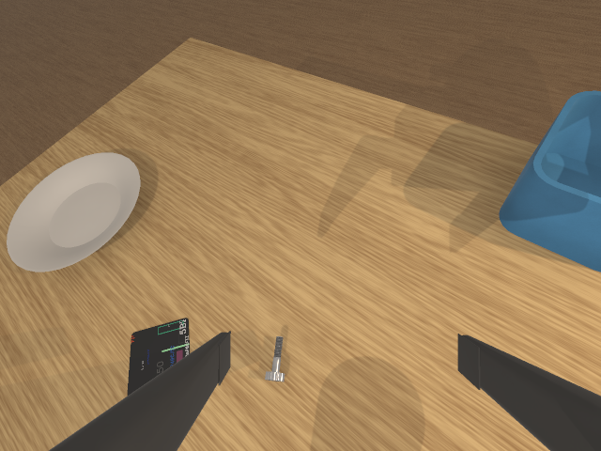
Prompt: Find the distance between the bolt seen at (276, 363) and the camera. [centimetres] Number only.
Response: 23.4

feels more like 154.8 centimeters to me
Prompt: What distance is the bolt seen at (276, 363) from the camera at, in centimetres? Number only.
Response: 23.4

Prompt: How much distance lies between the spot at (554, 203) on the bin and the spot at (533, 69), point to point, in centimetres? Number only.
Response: 146.6

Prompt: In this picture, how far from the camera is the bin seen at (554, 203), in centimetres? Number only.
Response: 21.3

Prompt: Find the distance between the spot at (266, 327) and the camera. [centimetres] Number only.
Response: 25.9

